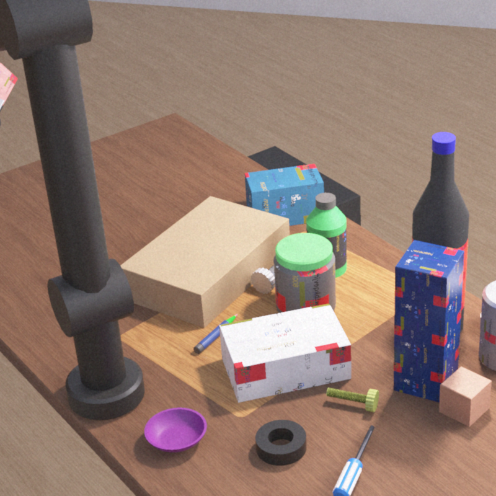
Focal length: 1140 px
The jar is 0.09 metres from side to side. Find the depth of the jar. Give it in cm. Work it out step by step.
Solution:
True span = 9.0 cm (given)
Endpoints: (274, 273), (335, 271)
Span in the image = sqrt((335 - 274)^2 + (273 - 271)^2) = 61 px
Distance from the camera = focal length * true span / span in the image = 1140 * 9.0 / 61 = 168.2 cm
